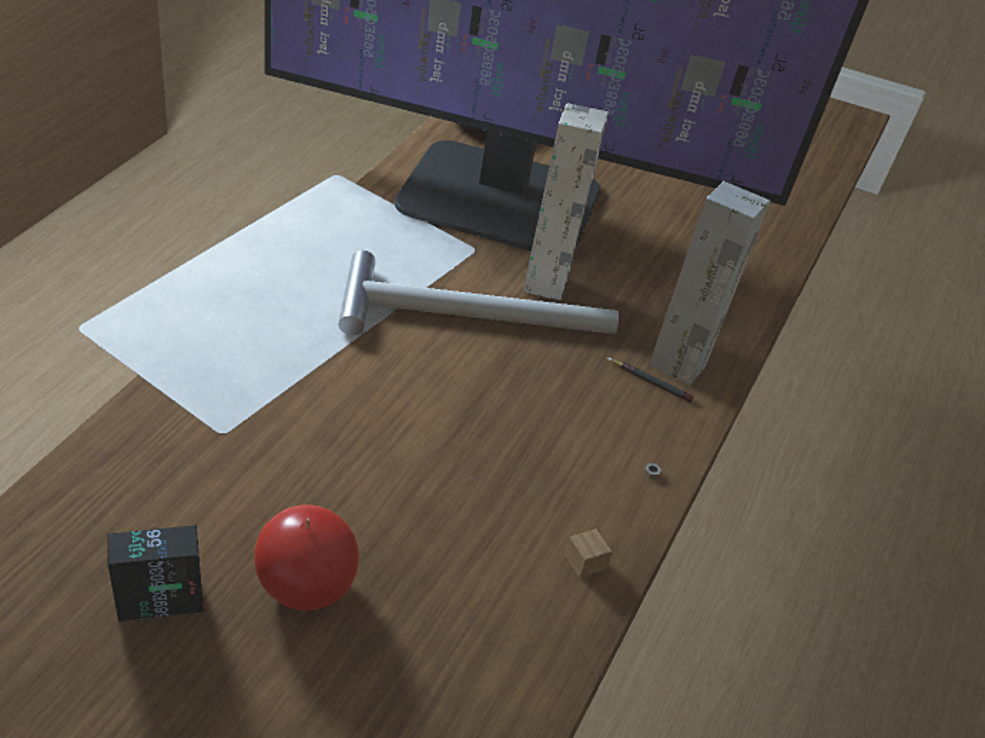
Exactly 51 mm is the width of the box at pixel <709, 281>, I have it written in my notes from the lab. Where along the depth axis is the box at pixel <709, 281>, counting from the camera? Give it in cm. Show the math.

Actual size = 5.1 cm (your figure)
Endpoints: (681, 273), (732, 293)
Apparent size = sqrt((732 - 681)^2 + (293 - 273)^2) = 55 px
Focal length ≈ 1070 px
Distance = focal length * actual size / apparent size = 1070 * 5.1 / 55 = 99.2 cm
